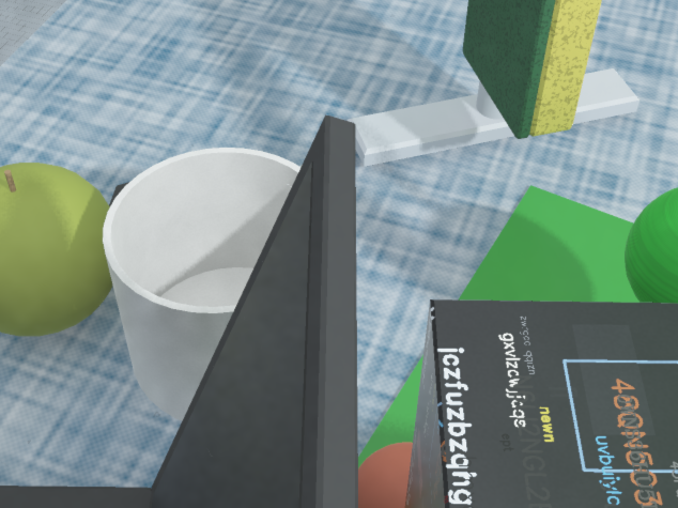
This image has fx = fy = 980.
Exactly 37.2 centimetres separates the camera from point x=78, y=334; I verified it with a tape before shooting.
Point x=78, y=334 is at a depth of 37.2 centimetres.
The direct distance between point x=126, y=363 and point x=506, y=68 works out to 18.1 centimetres.
